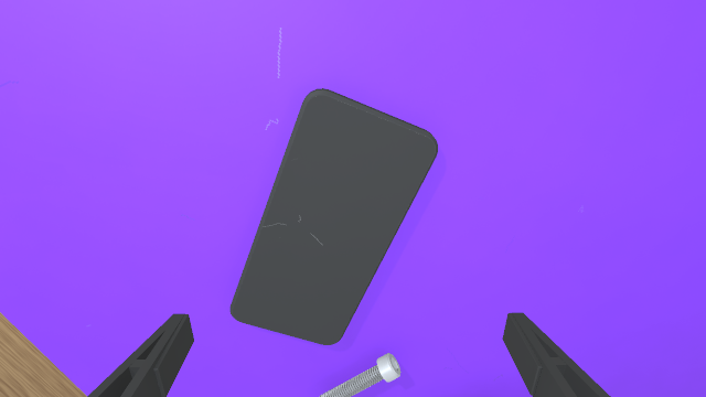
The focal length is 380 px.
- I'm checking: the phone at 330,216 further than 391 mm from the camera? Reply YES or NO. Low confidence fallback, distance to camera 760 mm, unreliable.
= NO.
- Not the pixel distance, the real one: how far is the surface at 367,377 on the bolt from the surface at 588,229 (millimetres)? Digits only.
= 160
